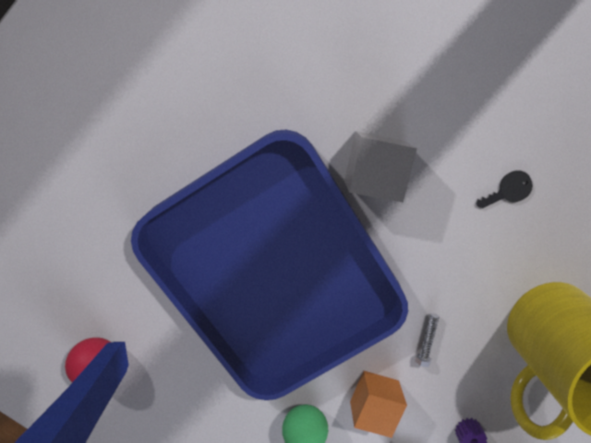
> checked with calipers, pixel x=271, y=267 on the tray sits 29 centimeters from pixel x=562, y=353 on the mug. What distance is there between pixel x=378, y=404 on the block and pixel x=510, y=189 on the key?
26.5 centimeters
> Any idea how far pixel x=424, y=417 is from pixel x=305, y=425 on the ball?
15.2 centimeters
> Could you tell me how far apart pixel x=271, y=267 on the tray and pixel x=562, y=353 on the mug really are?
29 centimeters
